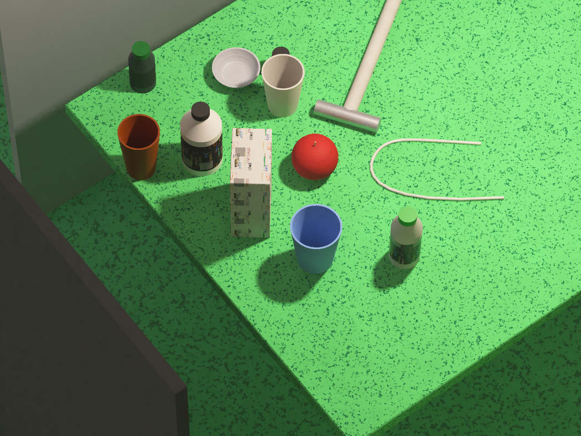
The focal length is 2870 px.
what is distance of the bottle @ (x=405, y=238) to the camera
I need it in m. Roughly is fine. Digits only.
4.6
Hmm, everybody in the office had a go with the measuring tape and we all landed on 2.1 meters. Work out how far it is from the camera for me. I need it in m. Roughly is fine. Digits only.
2.1
